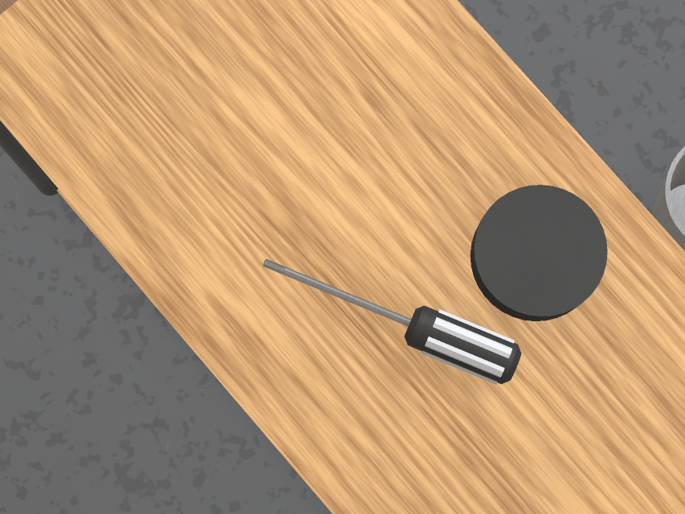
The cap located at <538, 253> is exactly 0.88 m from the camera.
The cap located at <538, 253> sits 0.88 m from the camera.
